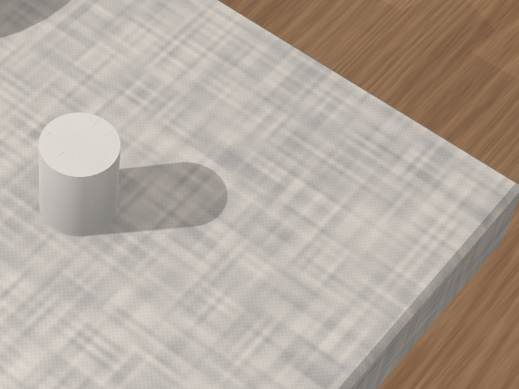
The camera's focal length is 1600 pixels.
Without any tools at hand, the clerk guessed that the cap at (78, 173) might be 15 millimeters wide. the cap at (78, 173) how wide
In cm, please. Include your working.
Depth ~ 42.0 cm
Edges: (39, 174), (118, 174)
Apparent size = 118 - 39 = 79 px
Actual size = depth * apparent size / focal length = 42.0 * 79 / 1600 = 2.1 cm
